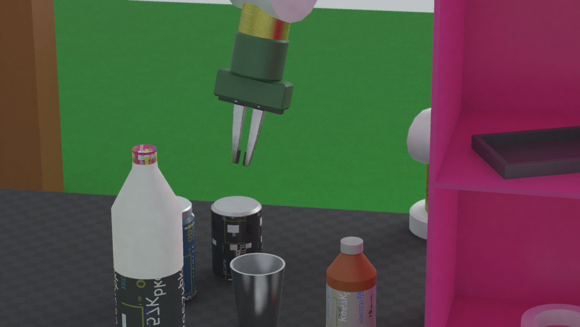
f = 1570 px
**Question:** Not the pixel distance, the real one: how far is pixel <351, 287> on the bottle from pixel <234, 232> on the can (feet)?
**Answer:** ~0.9 feet

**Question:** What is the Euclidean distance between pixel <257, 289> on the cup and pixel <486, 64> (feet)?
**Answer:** ~1.4 feet

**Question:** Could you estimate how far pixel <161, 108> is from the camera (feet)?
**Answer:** ~17.9 feet

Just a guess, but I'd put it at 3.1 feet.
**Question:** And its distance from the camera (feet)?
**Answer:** ~17.9 feet

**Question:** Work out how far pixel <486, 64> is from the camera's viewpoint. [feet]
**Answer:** ~7 feet

